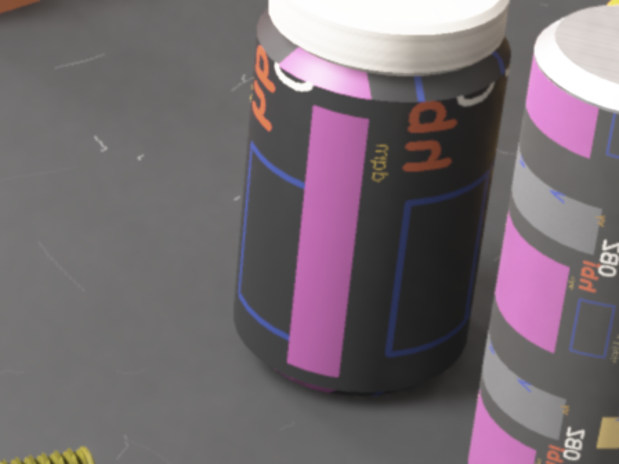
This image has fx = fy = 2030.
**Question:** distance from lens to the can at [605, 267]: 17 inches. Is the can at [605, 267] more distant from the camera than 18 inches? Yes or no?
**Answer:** no

